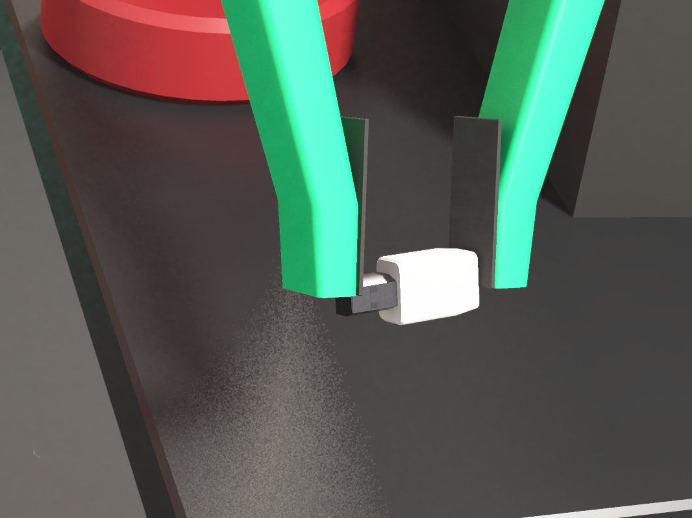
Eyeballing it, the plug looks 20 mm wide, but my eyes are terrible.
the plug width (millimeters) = 16
